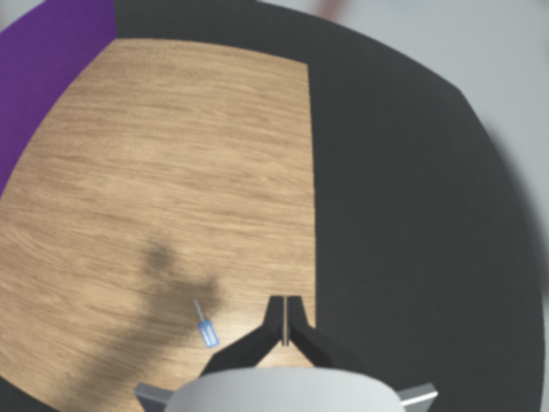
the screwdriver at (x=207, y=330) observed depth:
0.323 m
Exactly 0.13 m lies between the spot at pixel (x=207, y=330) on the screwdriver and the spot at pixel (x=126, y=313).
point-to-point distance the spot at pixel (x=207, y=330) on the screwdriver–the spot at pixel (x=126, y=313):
0.13 m
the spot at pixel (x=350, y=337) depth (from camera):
1.047 m
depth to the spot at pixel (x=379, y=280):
1.225 m
